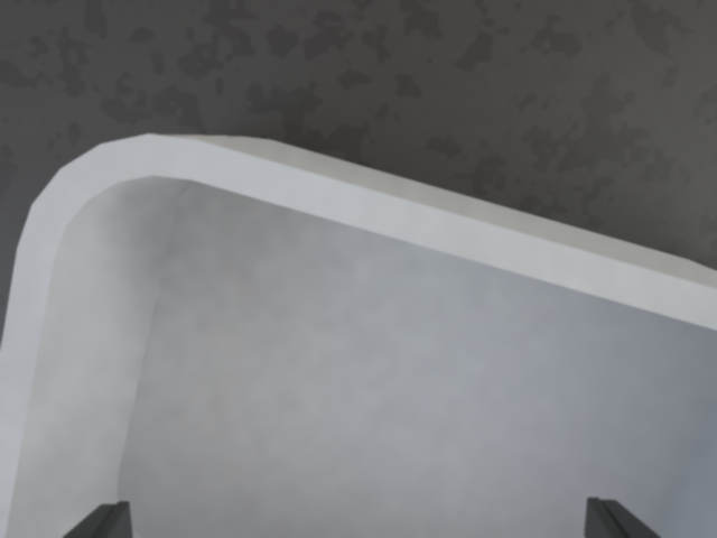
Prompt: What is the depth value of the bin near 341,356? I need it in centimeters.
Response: 17.1 centimetres

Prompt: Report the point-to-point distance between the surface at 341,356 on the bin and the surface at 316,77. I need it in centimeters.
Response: 7.5 centimetres

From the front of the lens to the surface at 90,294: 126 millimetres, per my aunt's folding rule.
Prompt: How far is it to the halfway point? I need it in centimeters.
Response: 6.3 centimetres

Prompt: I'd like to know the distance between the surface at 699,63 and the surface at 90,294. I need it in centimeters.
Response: 15.3 centimetres

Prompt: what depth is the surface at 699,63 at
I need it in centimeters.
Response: 15.4 centimetres

